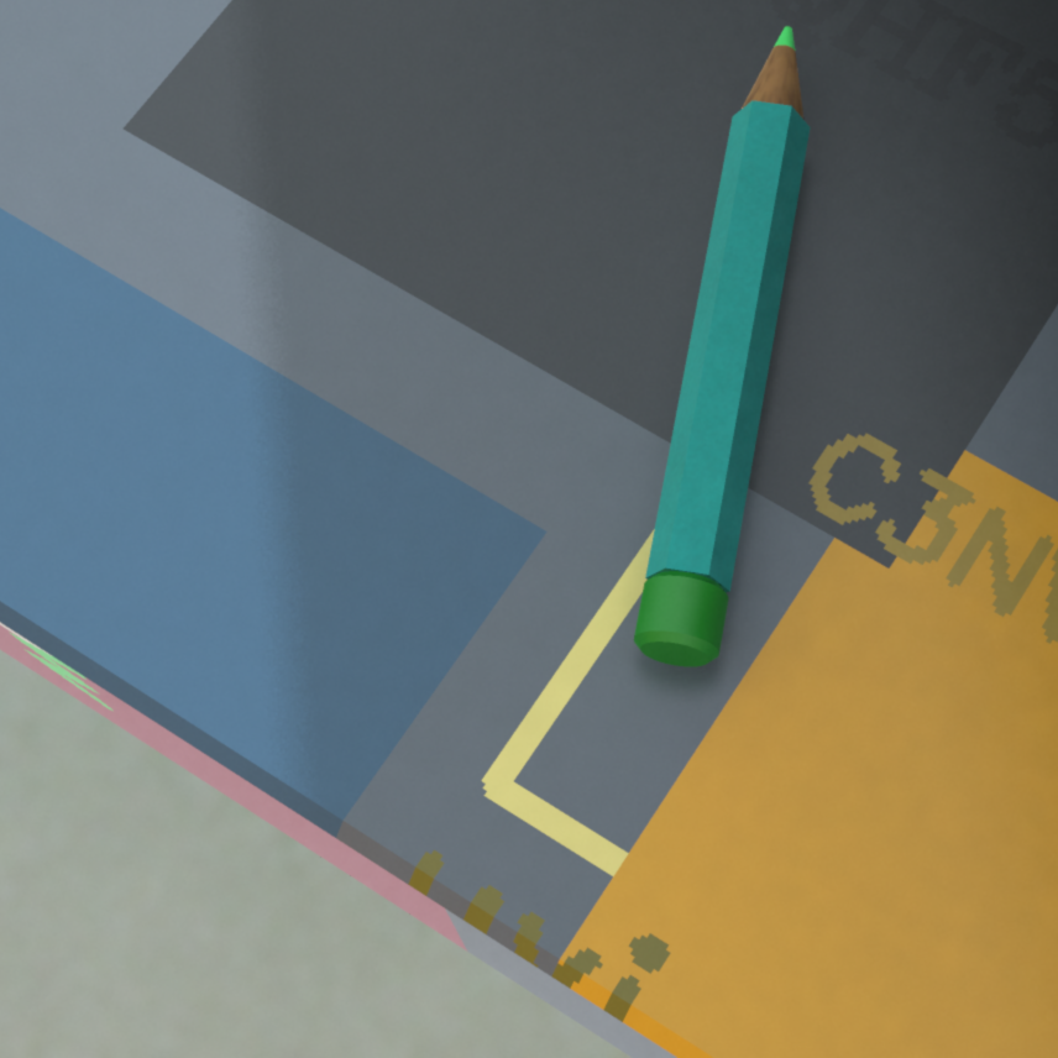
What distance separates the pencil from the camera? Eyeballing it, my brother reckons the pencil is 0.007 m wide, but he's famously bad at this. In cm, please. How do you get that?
Real span ~ 1.0 cm
Edges: (691, 338), (770, 353)
Span in the image = sqrt((770 - 691)**2 + (353 - 338)**2) = 80 px
Focal length ~ 2210 px
Depth = focal length * real span / span in the image = 2210 * 1.0 / 80 = 27.6 cm
